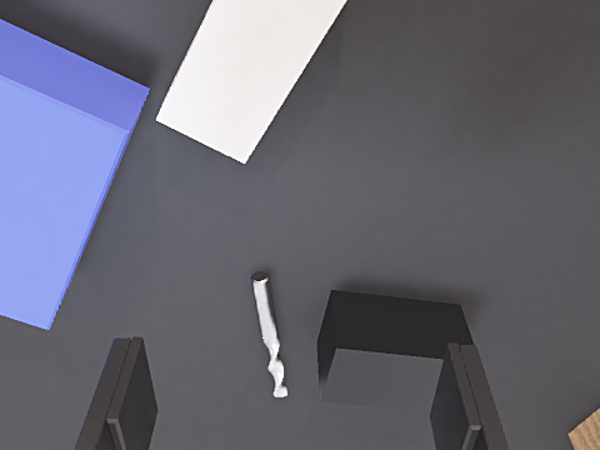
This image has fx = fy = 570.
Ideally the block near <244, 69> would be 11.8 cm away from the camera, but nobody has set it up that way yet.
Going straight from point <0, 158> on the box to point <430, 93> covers 11.6 cm.
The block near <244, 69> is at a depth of 14.4 cm.
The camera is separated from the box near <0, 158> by 14.2 cm.
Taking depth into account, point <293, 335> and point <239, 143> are 9.4 cm apart.
